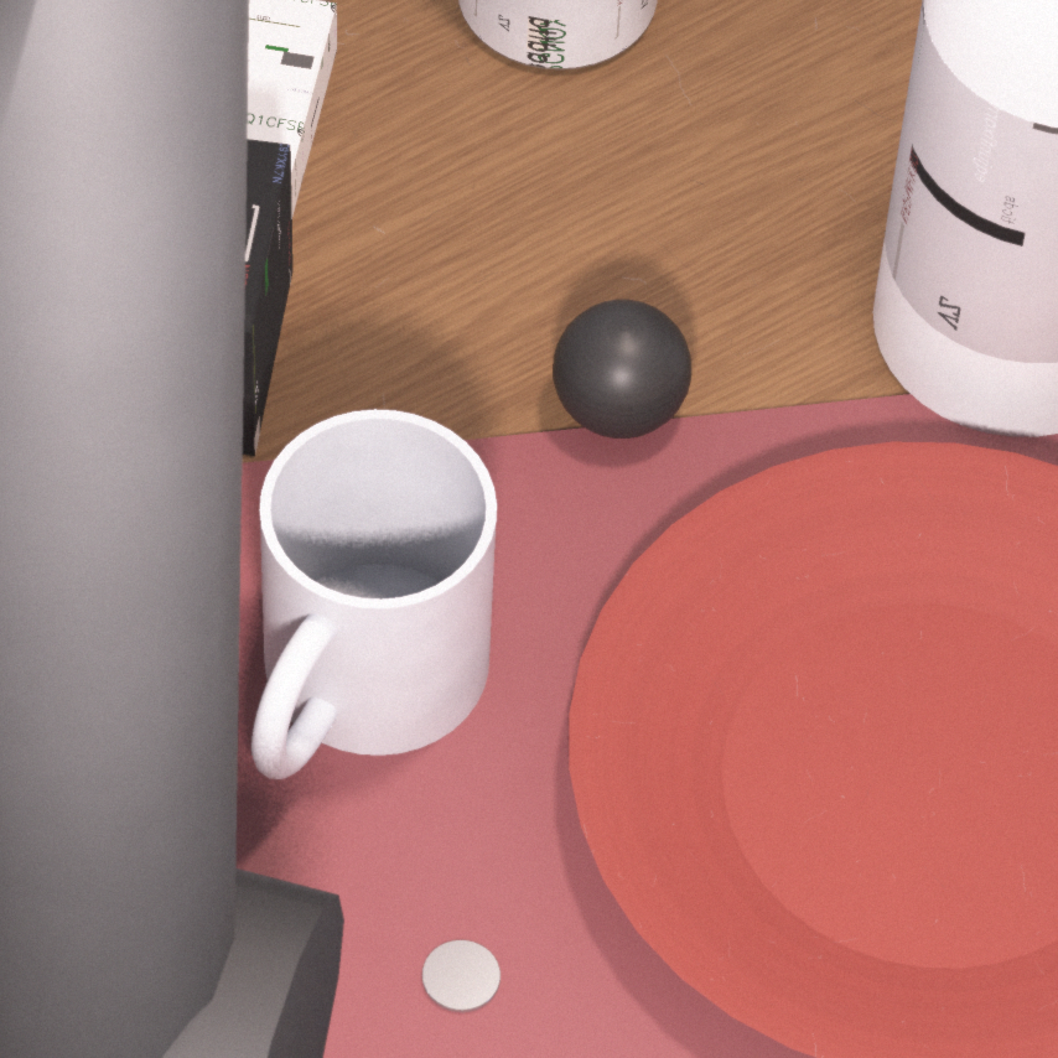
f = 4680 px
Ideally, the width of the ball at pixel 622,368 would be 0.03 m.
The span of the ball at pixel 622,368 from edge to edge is 0.04 m.
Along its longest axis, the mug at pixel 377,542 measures 0.1 m.
